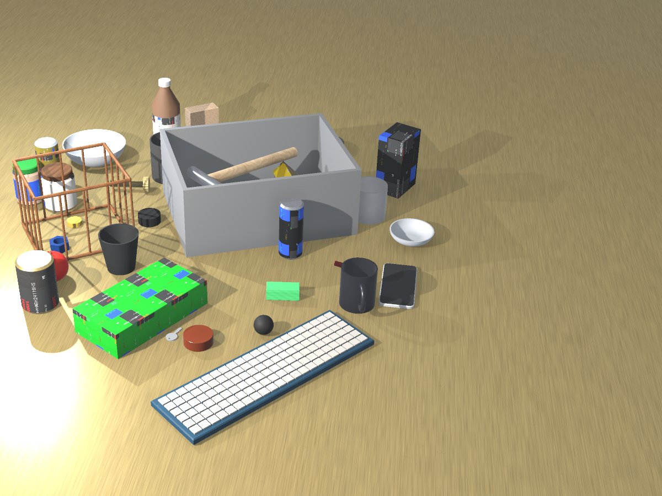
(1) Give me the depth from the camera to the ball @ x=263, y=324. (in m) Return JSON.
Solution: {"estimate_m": 1.92}
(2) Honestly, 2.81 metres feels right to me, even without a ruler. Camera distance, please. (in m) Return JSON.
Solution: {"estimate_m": 1.92}
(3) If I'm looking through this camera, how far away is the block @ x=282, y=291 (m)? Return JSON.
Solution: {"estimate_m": 2.04}
